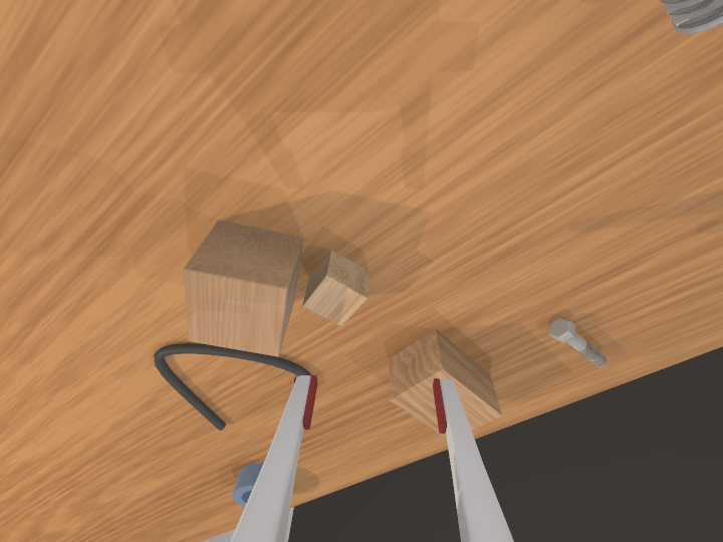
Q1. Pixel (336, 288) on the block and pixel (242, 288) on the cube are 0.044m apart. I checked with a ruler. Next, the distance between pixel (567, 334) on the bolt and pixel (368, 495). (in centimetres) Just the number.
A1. 62.2

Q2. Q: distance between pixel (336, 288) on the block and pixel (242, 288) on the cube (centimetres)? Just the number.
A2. 4.4

